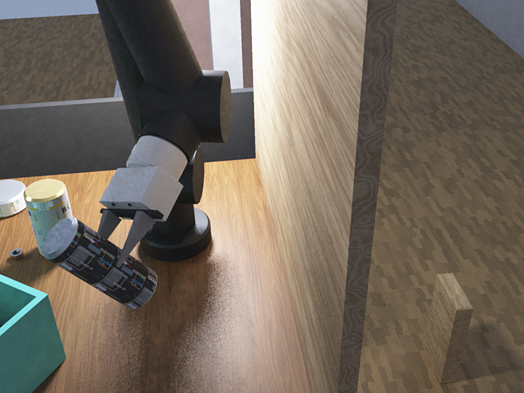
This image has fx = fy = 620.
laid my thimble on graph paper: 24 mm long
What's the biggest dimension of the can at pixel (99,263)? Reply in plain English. around 139 mm
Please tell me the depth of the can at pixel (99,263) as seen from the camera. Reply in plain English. Roughly 677 mm.
